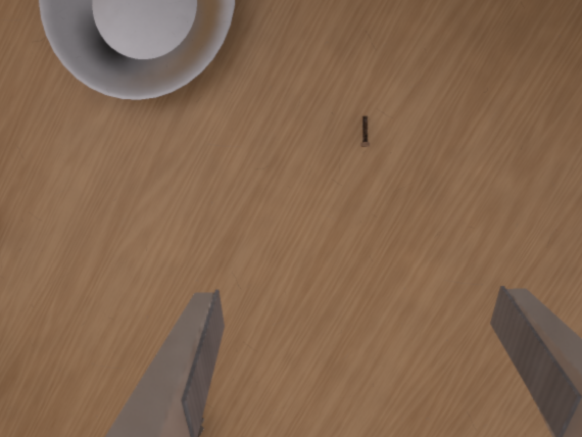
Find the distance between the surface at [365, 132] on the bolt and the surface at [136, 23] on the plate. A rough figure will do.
18 cm
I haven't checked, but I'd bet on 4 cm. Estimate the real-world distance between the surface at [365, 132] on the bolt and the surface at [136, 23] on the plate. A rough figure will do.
18 cm
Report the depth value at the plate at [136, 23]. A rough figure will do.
28 cm
